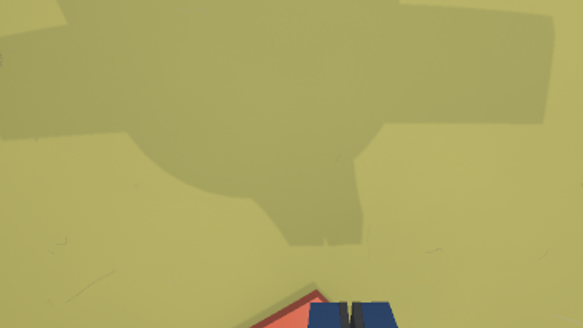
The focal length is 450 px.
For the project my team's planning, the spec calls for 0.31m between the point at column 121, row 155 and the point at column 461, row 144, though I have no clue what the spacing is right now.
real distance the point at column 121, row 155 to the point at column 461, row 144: 0.08m
